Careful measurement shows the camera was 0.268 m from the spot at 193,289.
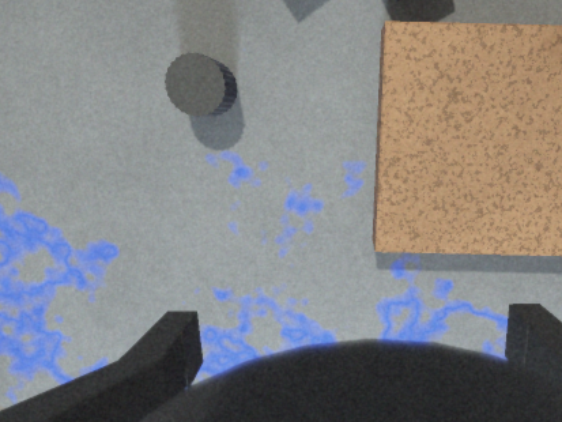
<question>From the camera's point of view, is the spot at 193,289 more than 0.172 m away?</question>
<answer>yes</answer>
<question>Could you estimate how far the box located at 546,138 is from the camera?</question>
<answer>The camera is 0.2 m from the box located at 546,138.</answer>
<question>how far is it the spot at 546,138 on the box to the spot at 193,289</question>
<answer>0.204 m</answer>
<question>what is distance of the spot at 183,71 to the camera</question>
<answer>That's 0.218 m.</answer>
